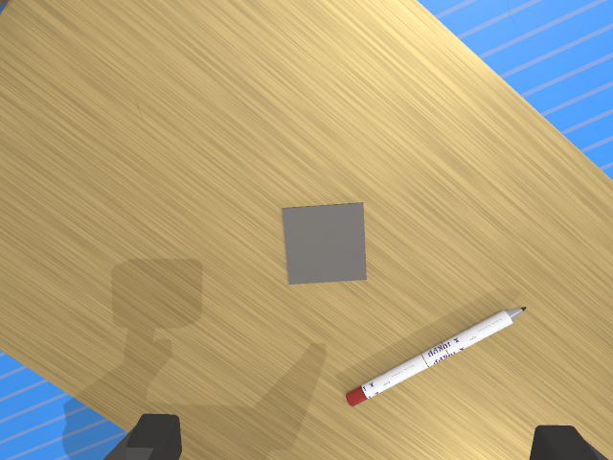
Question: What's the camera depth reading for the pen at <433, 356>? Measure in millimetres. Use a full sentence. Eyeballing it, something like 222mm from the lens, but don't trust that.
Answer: Relative to the camera, the pen at <433, 356> sits at a depth of 268mm.

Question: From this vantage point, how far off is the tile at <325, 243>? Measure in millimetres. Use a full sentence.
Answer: The camera depth at the tile at <325, 243> is 258mm.

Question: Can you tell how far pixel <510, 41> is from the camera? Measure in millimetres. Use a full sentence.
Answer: The distance between the lens and pixel <510, 41> is 230mm.

